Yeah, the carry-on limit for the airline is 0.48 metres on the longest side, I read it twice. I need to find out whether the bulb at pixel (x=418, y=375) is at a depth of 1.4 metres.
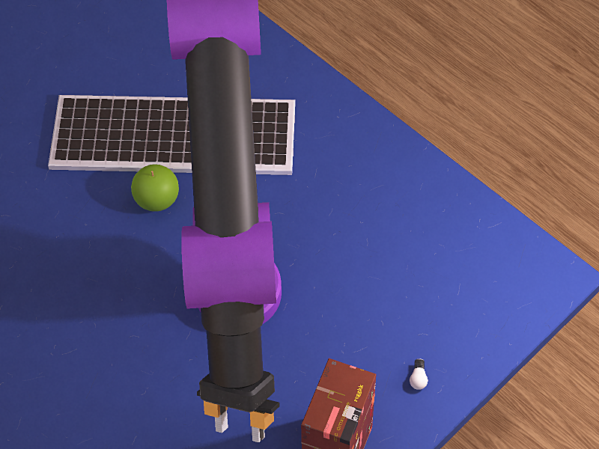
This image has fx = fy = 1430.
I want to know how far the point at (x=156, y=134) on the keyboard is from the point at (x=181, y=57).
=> roughly 0.54 metres
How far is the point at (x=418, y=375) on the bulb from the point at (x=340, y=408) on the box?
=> roughly 0.21 metres
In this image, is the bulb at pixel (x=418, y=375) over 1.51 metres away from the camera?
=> yes
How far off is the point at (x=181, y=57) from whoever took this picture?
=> roughly 1.58 metres
